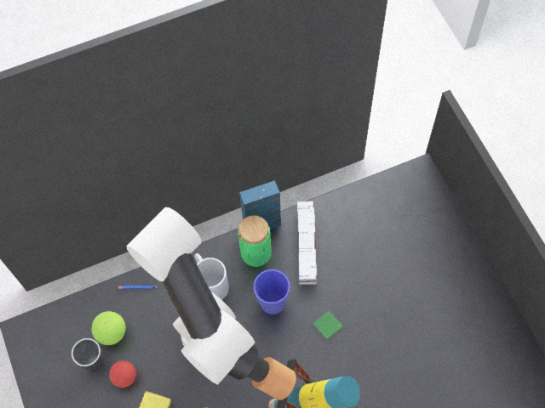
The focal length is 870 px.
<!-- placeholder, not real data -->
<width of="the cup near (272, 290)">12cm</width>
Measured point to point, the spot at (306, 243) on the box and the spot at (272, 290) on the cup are 14cm apart.
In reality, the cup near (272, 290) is 8cm wide.
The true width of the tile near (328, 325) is 5cm.
